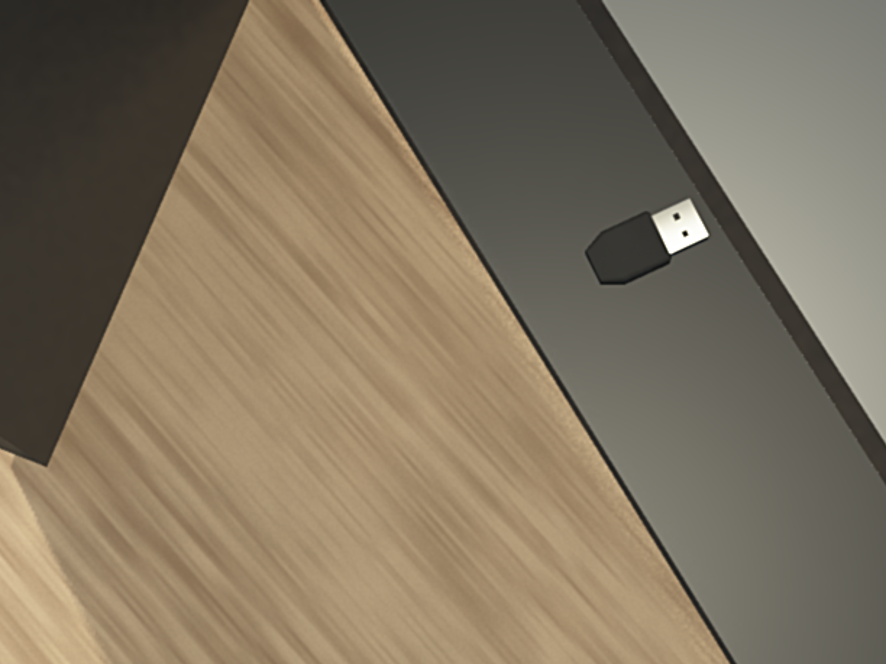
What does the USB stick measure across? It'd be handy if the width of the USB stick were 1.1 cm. 1.5 cm
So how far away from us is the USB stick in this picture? 63 cm
